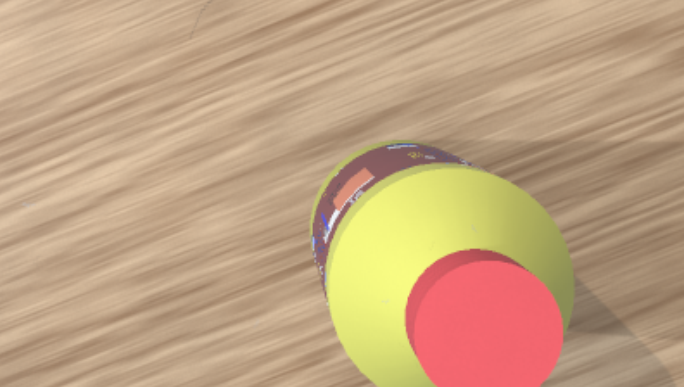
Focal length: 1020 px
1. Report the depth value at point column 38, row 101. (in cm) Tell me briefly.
Estimated at 32.8 cm.
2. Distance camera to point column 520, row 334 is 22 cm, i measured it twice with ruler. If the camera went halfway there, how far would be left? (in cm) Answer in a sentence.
That comes to 11 cm.
